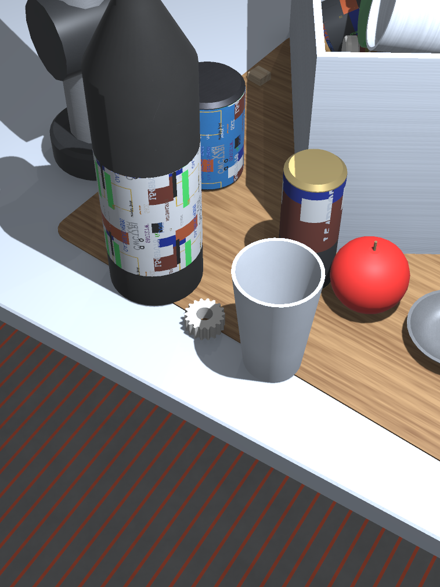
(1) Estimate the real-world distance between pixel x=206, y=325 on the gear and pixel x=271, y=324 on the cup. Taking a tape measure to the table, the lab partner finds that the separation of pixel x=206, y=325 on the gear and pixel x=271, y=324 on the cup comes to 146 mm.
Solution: 146 mm
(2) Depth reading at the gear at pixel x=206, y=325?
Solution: about 1073 mm
